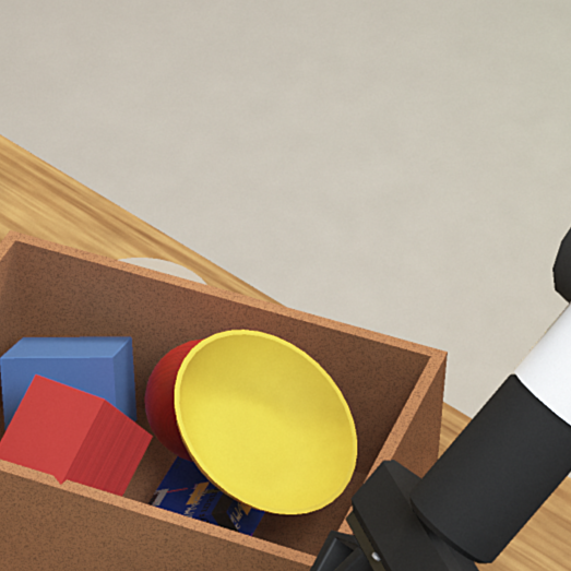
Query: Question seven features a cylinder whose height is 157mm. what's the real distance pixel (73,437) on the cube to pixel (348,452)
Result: 170mm
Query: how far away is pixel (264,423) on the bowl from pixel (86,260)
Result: 173mm
